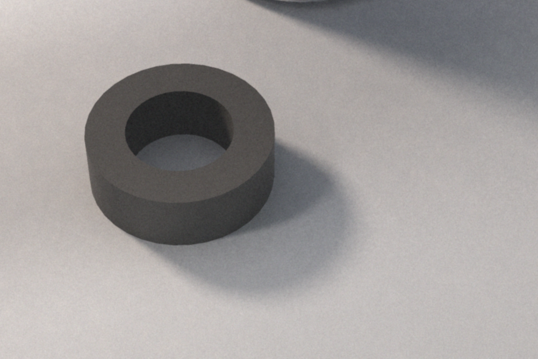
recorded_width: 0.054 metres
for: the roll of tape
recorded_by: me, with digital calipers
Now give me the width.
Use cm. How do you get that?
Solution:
Actual size ≈ 5.4 cm (from the question)
No estimate is needed, so the answer is 5.4 cm.
